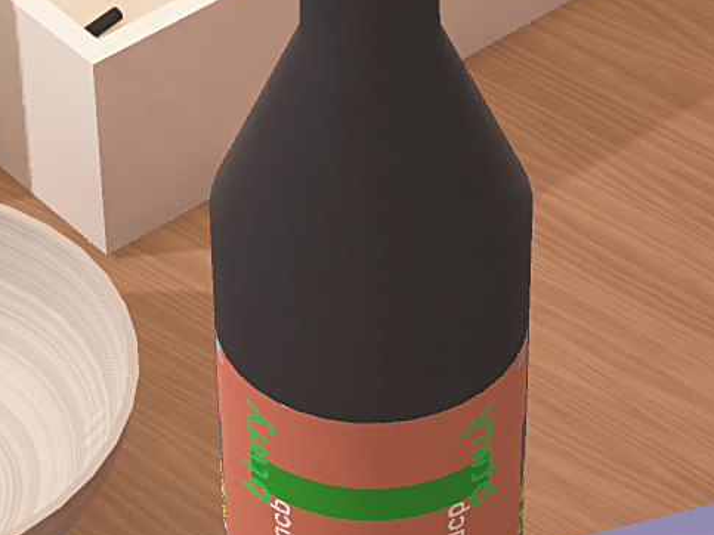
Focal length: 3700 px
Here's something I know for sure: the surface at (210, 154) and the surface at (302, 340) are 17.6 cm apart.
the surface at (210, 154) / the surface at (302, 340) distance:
17.6 cm
